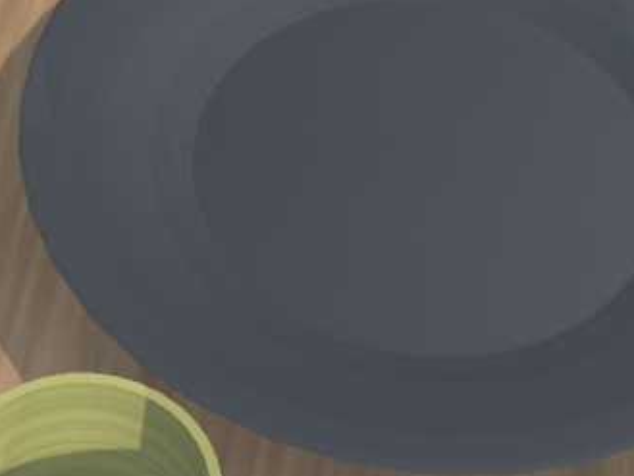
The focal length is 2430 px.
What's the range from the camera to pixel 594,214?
30.8 inches
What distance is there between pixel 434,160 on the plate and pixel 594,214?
2.1 inches
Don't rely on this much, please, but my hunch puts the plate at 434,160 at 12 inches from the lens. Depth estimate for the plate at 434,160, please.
31.2 inches
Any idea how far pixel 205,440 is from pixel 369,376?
4.4 inches
